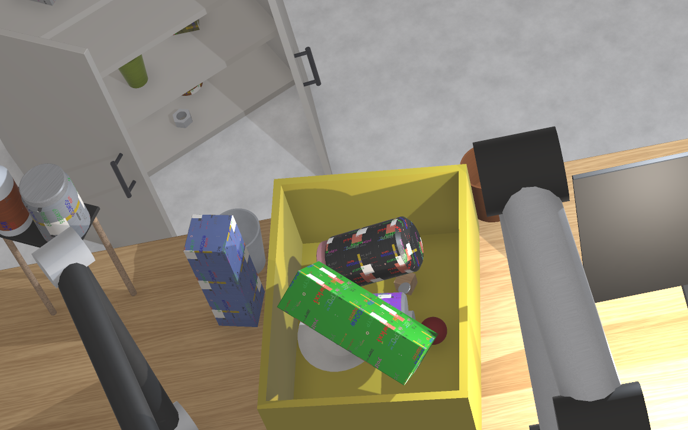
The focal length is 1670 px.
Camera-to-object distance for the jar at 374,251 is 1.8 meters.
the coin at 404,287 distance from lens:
1.81 meters.
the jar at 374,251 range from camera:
1.8 meters.
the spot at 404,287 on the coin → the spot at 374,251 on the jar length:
0.05 meters.
